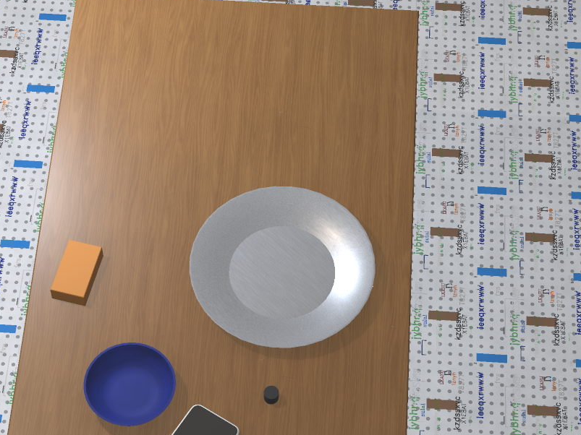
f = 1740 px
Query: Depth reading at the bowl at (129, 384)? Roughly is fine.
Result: roughly 7 feet
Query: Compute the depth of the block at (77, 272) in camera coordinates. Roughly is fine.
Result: roughly 8 feet
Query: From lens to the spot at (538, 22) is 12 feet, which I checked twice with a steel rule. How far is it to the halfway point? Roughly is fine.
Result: 6 feet
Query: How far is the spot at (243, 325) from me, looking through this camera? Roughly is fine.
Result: roughly 8 feet
